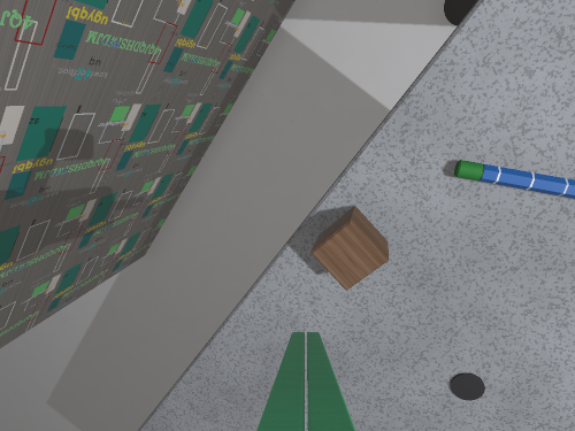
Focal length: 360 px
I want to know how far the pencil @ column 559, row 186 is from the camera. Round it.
Maybe 21 cm.

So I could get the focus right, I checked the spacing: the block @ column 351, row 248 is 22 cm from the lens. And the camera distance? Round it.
22 cm, going by the figure you gave.

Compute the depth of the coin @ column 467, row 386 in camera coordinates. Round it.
The camera is 26 cm from the coin @ column 467, row 386.

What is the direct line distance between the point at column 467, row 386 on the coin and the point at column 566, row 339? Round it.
Straight line: 7 cm.

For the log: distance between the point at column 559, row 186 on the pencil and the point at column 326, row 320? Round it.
It comes to 18 cm.

